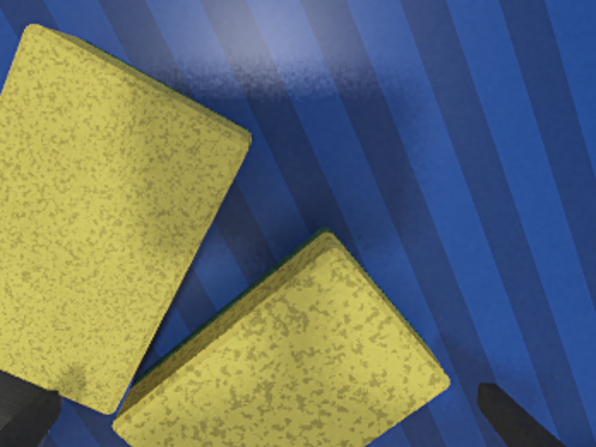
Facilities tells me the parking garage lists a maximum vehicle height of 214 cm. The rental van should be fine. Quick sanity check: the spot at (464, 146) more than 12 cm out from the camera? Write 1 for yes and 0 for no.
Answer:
1
